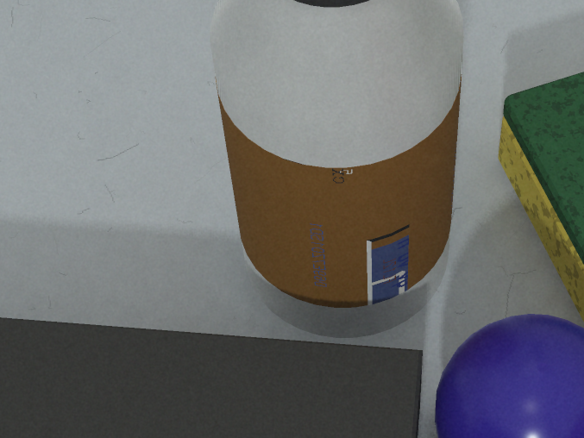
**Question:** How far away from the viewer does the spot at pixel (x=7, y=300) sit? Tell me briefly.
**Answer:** I'd say 35.8 cm.

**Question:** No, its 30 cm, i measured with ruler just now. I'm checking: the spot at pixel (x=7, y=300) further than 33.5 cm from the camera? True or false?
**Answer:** false

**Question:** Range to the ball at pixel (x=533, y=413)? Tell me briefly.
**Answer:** The camera is 24.2 cm from the ball at pixel (x=533, y=413).

